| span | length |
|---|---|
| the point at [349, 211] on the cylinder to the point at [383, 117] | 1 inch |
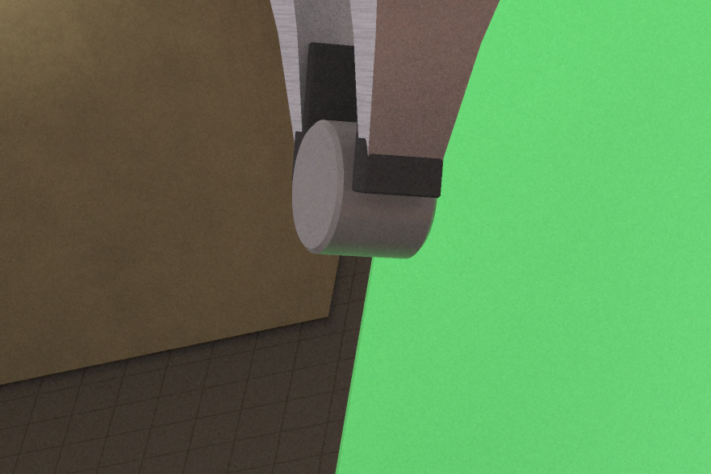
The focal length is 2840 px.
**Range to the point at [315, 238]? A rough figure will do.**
That's 27 inches.

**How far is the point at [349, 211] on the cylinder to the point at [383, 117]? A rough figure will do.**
I get 1 inch.

